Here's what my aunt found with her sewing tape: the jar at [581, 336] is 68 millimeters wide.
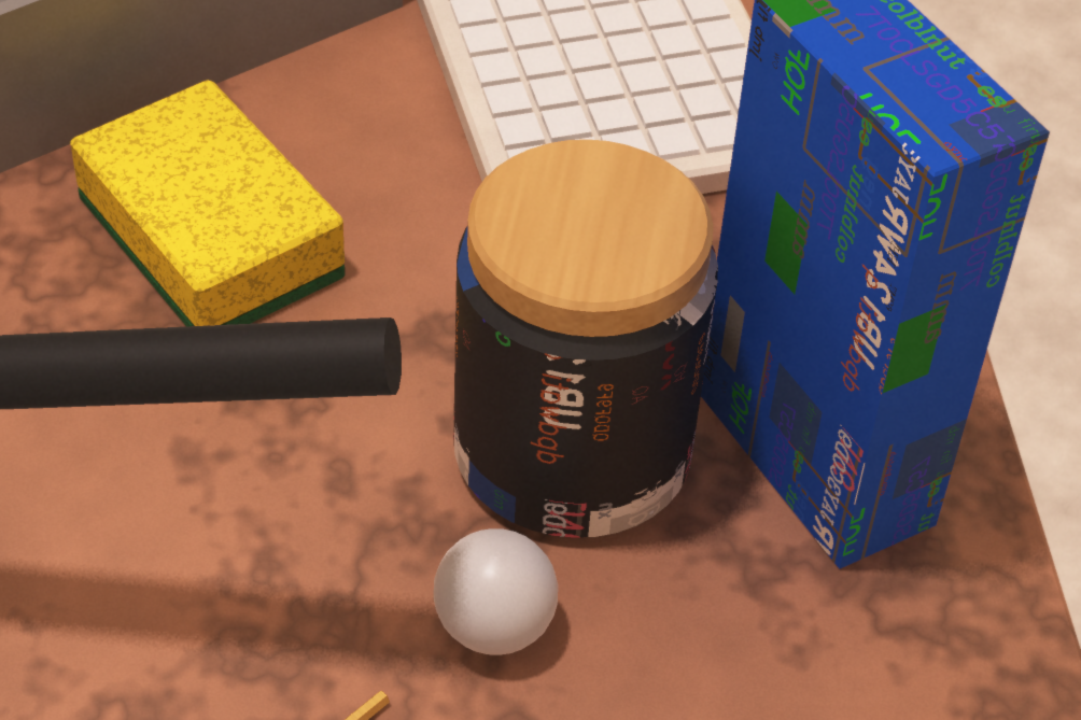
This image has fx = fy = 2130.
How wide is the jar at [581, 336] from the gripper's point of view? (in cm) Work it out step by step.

Physical size = 6.8 cm (given)
There's nothing to calculate: the width is 6.8 cm.
